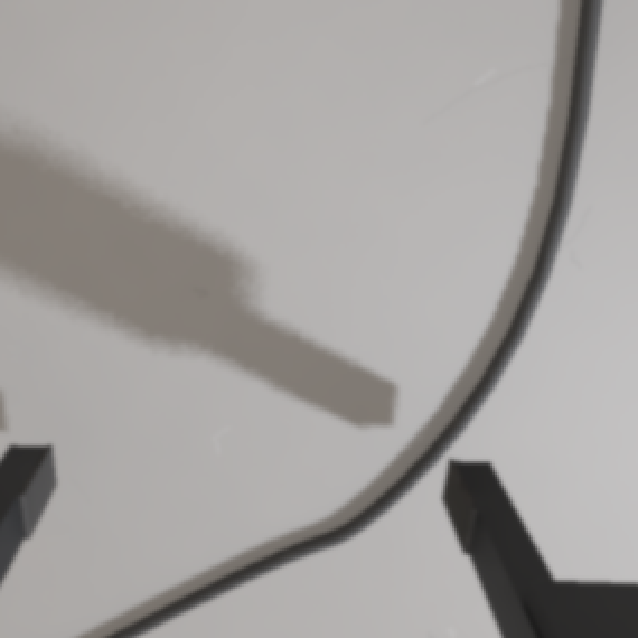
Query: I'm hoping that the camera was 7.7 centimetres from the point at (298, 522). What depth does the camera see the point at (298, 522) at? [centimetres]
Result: 14 centimetres
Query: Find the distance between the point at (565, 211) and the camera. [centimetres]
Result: 10.9 centimetres
